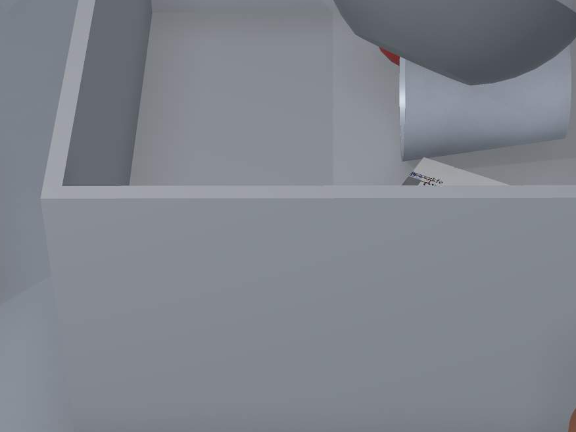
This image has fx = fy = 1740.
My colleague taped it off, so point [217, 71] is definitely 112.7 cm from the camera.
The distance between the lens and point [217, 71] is 112.7 cm.
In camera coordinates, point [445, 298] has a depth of 80.9 cm.
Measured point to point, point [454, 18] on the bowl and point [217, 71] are 28 cm apart.
